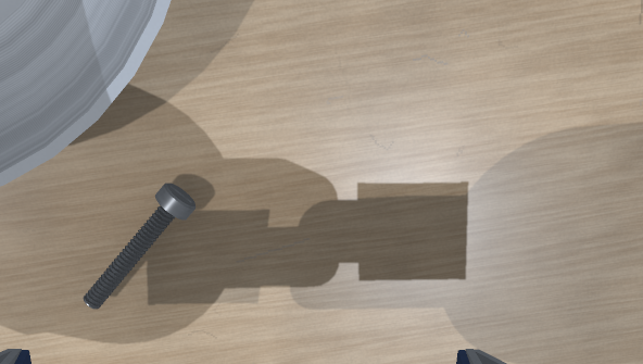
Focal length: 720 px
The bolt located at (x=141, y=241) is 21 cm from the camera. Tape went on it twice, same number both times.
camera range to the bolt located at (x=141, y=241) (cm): 21
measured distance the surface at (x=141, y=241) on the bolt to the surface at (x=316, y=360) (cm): 7
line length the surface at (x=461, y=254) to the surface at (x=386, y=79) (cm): 6
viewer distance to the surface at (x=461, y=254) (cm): 23
